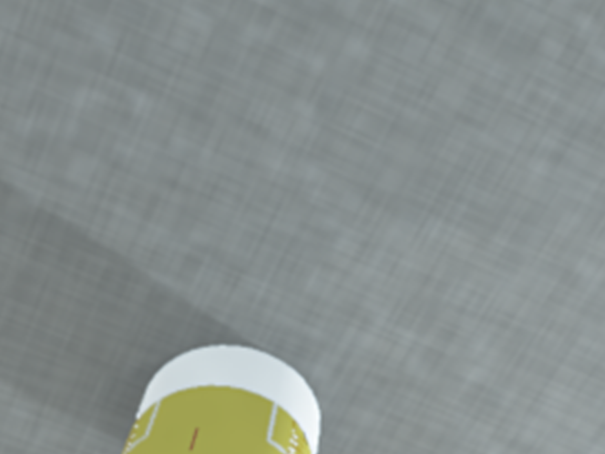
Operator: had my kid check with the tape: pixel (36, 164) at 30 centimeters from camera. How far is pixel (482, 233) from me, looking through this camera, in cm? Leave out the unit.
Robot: 29.7
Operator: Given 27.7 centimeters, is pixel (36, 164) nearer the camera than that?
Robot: nope
